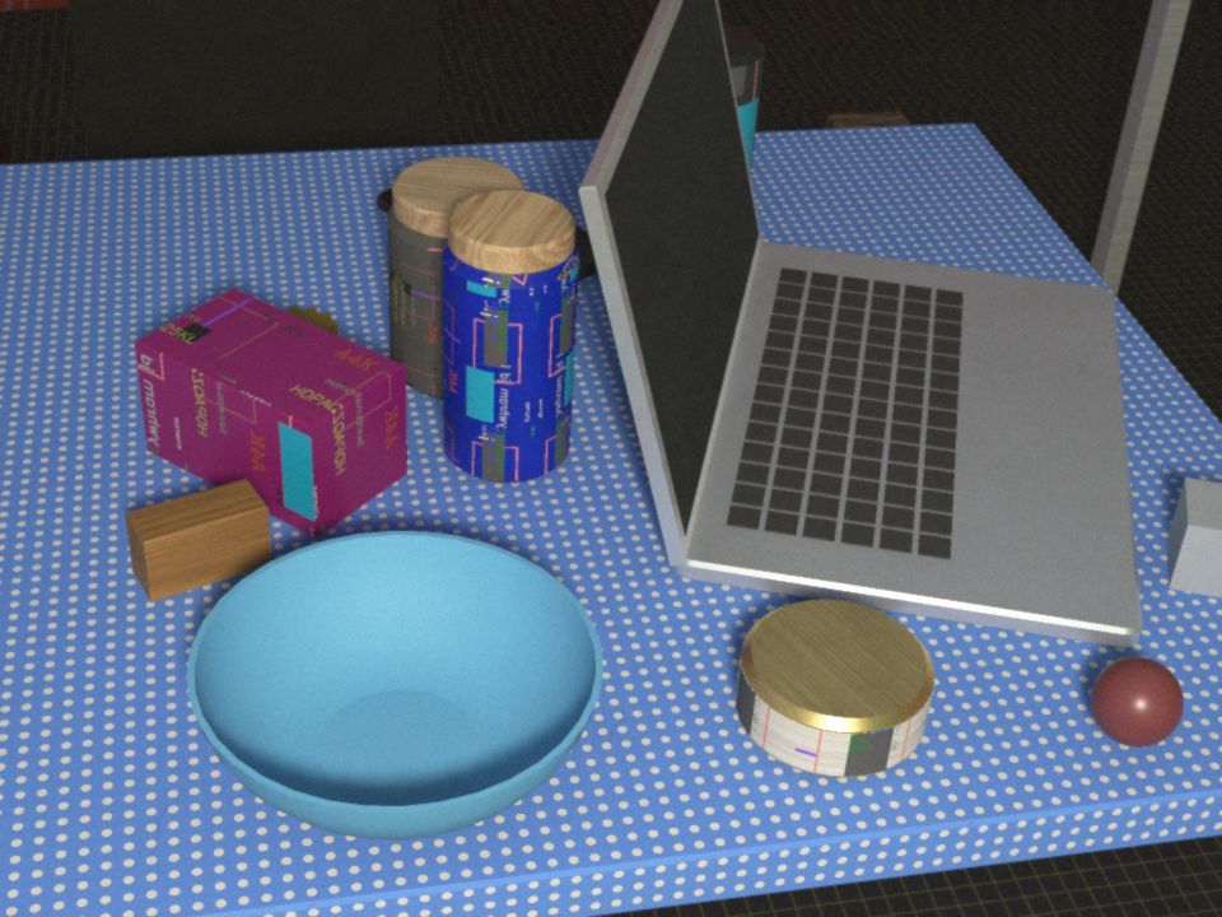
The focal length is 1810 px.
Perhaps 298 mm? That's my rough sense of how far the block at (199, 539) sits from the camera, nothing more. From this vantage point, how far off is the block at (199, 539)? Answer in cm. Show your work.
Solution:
Real size: about 6.5 cm
Endpoints: (131, 559), (268, 520)
Size in the image = sqrt((268 - 131)^2 + (559 - 520)^2) = 142 px
Depth = focal length * real size / size in the image = 1810 * 6.5 / 142 = 82.9 cm
